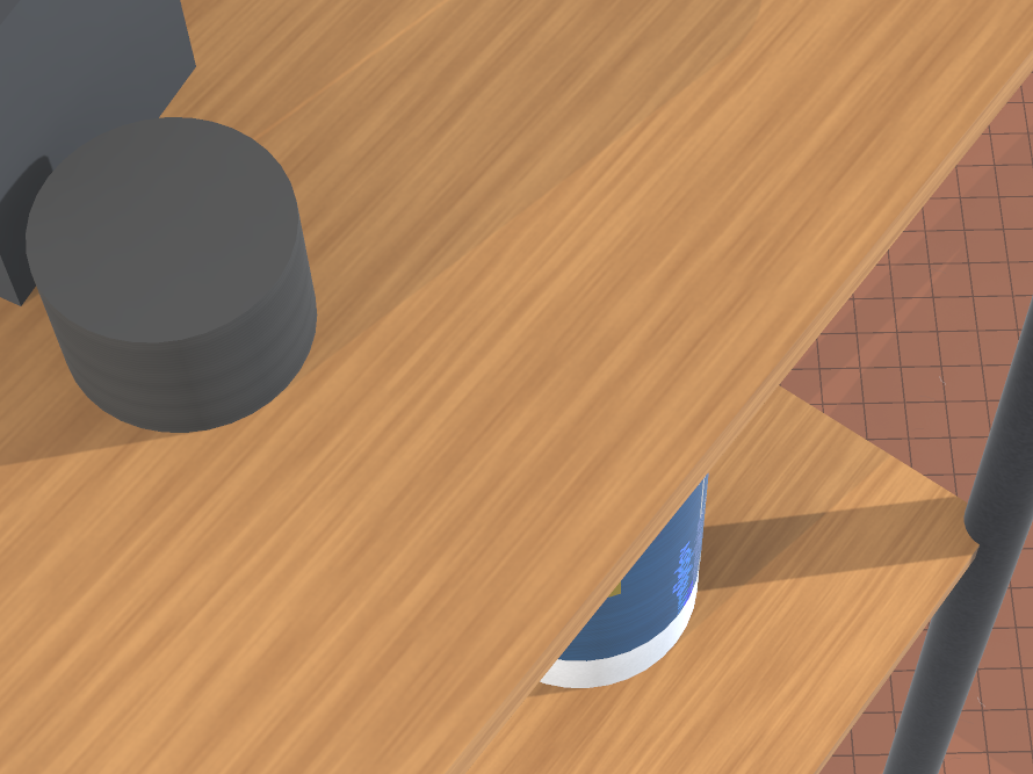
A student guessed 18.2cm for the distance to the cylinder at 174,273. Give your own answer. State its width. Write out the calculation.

Depth ≈ 24.9 cm
Edges: (45, 309), (303, 241)
Span in pixels = sqrt((303 - 45)^2 + (309 - 241)^2) = 267 px
Focal length ≈ 2270 px
Actual span = depth * span in pixels / focal length = 24.9 * 267 / 2270 = 2.9 cm
